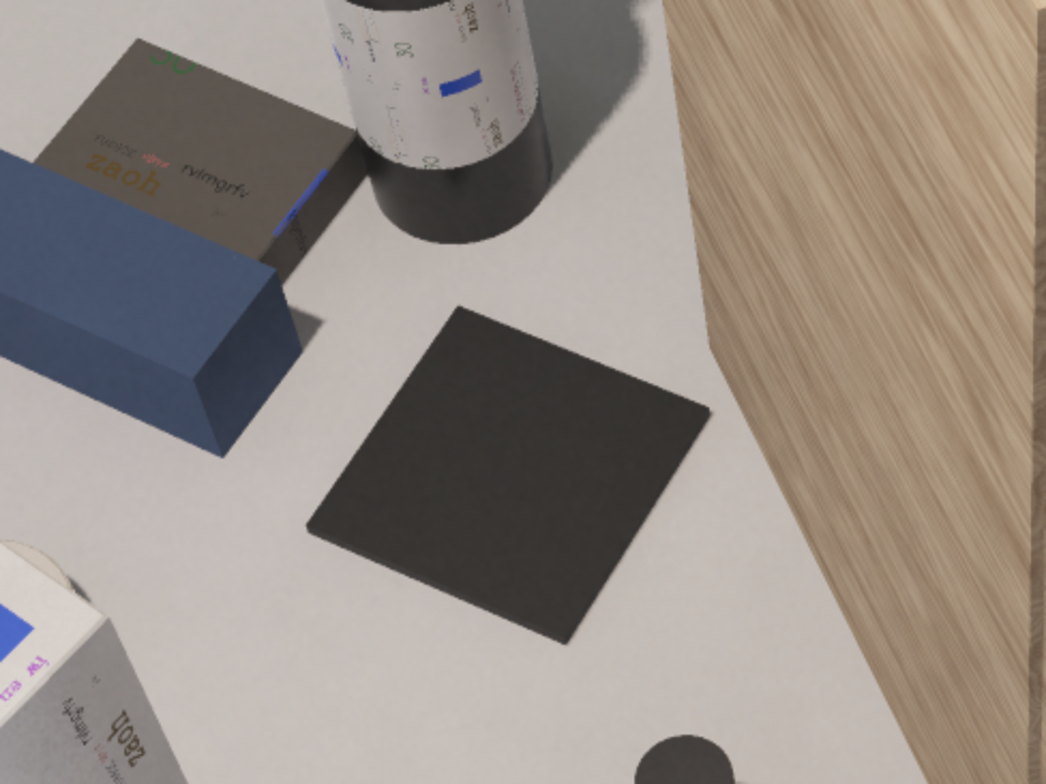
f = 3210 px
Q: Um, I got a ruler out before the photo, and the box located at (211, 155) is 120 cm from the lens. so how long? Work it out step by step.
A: Distance ≈ 120.0 cm, as given
Edges: (91, 96), (335, 215)
Apparent span = √((335 - 91)² + (215 - 96)²) = 271 px
Actual span = distance · apparent span / focal length = 120.0 · 271 / 3210 = 10.1 cm
